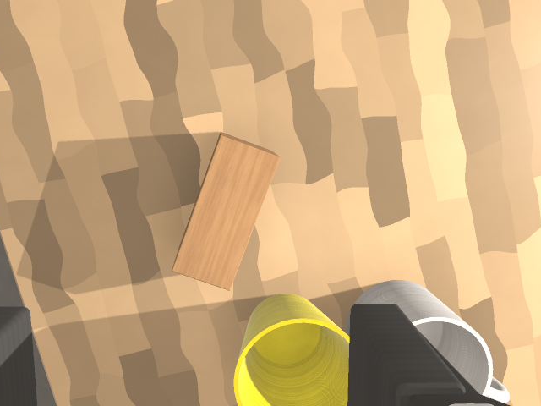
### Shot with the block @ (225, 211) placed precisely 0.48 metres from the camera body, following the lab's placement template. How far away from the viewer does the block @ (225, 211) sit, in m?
0.48

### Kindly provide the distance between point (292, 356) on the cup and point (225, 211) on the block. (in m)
0.204

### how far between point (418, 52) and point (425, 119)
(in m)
0.068

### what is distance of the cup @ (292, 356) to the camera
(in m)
0.591

